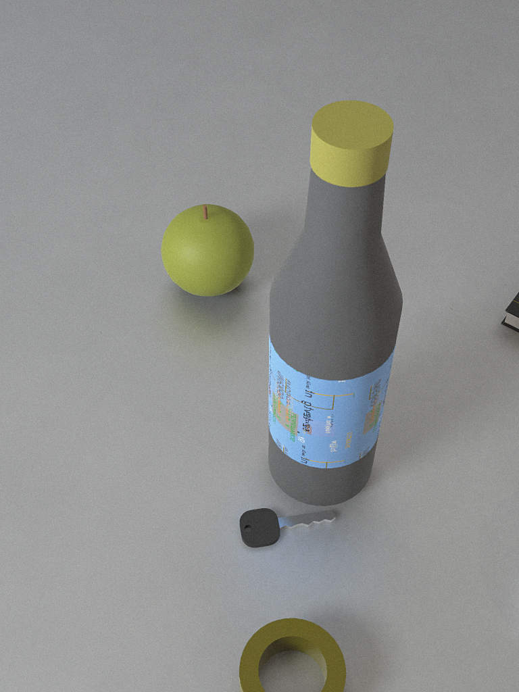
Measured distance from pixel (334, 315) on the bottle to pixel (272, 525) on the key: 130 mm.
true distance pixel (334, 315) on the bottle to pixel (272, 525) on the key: 130 mm
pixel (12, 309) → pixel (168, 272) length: 93 mm
